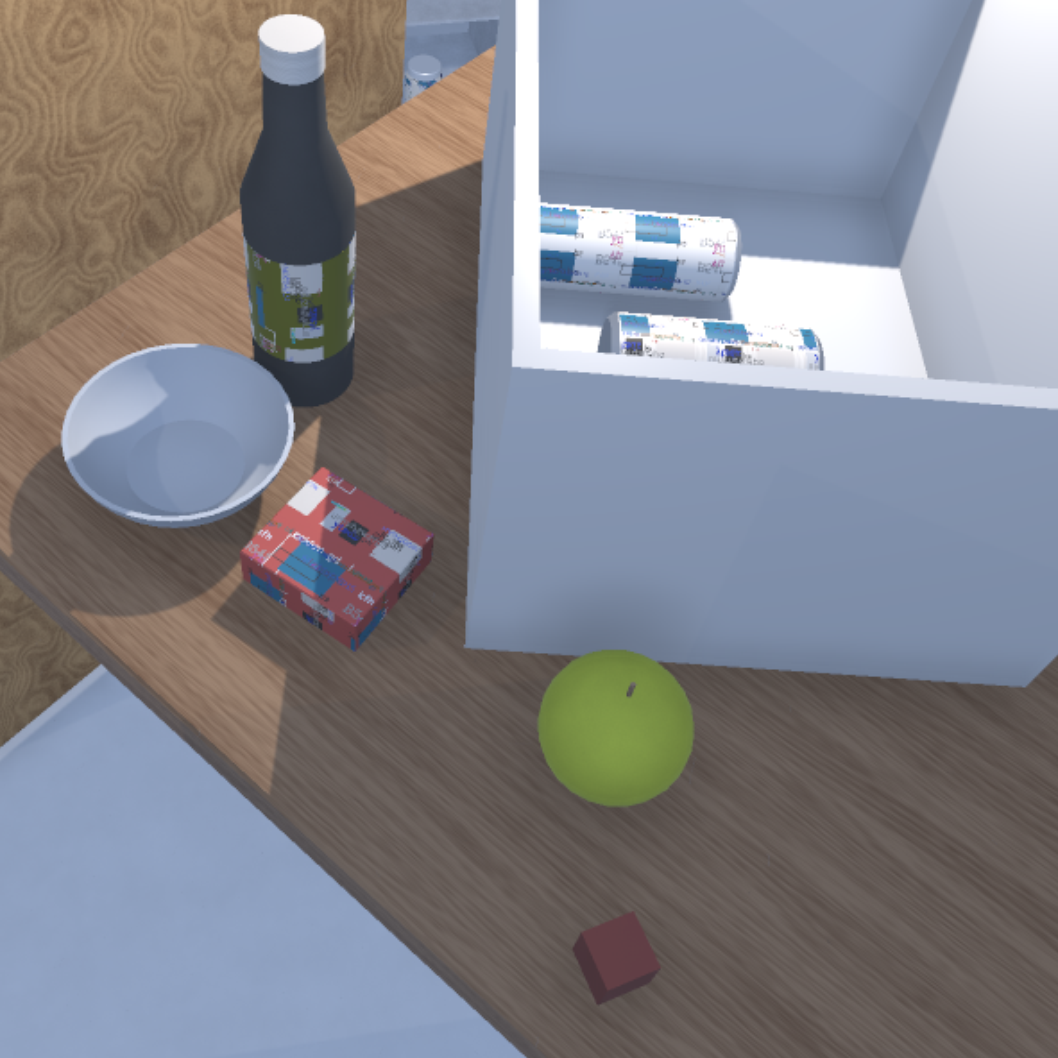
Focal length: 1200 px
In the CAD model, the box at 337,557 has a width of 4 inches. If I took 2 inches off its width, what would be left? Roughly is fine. 2 inches
